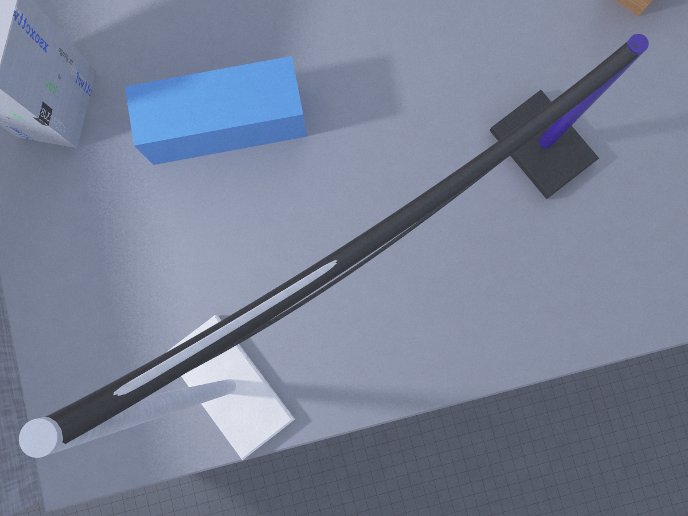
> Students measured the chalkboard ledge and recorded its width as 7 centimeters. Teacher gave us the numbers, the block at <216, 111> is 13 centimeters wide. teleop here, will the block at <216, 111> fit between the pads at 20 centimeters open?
yes
